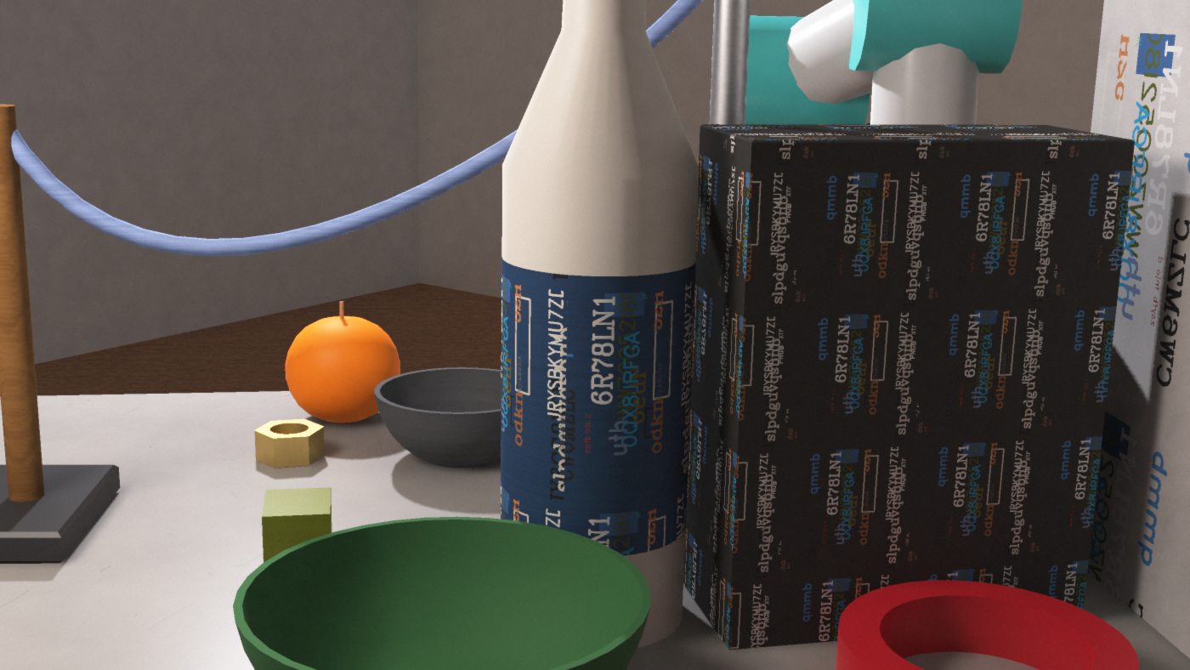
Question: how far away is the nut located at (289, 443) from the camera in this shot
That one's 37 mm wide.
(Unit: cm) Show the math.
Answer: True size = 3.7 cm (as stated)
Edge pixels: (255, 445), (323, 441)
Apparent size = √((323 - 255)² + (445 - 441)²) = 68 px
Focal length ≈ 1400 px
Depth = focal length · true size / apparent size = 1400 · 3.7 / 68 = 76.2 cm
